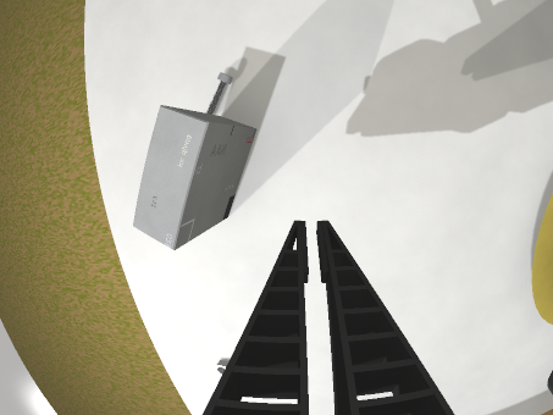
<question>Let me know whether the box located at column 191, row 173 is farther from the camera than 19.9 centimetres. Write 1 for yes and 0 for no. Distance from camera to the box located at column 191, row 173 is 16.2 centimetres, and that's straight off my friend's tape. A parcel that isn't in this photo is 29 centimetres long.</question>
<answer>0</answer>
